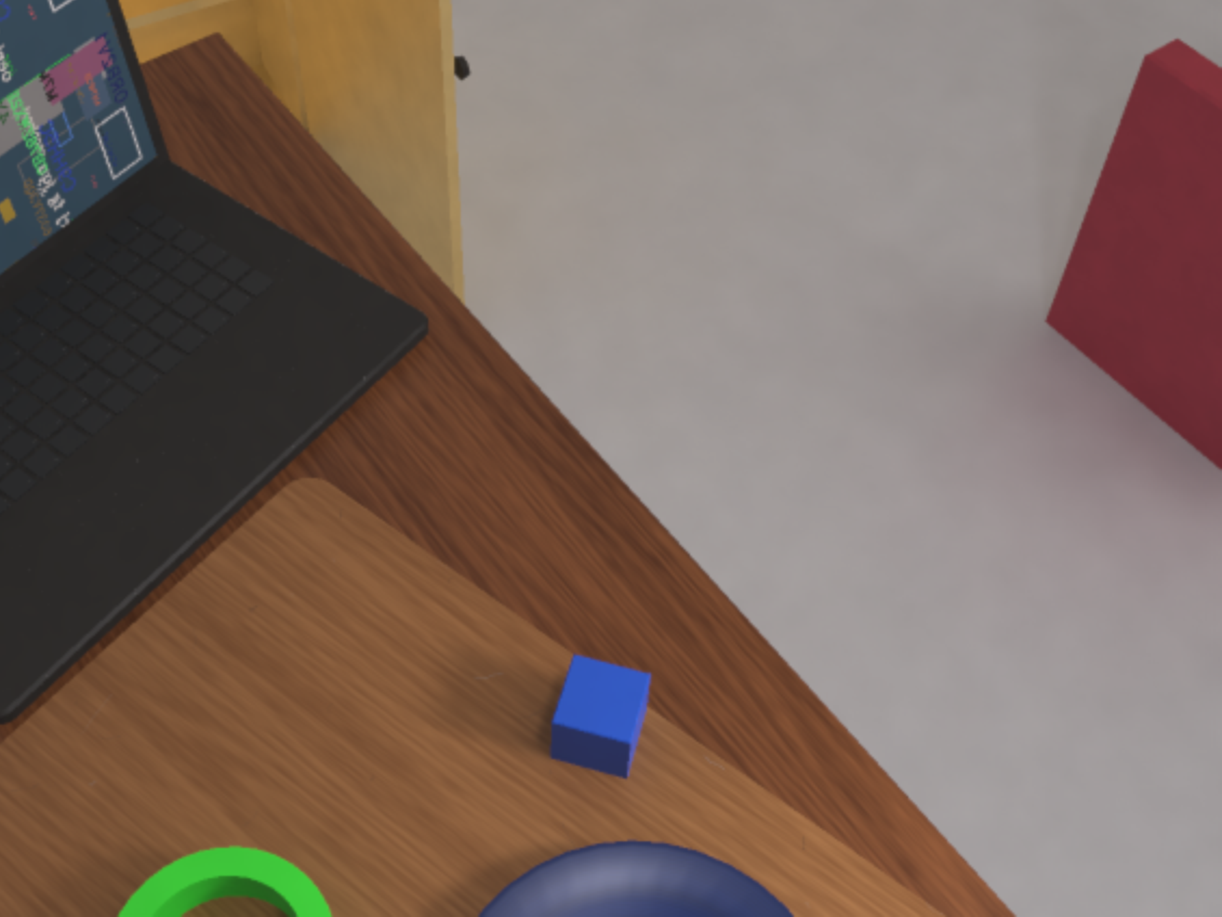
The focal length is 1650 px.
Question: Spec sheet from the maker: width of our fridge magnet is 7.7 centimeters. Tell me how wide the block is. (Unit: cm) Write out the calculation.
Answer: Distance from the camera ≈ 79.0 cm
Edges: (559, 705), (640, 727)
Span in pixels = sqrt((640 - 559)^2 + (727 - 705)^2) = 84 px
Actual span = distance from the camera * span in pixels / focal length = 79.0 * 84 / 1650 = 4.0 cm
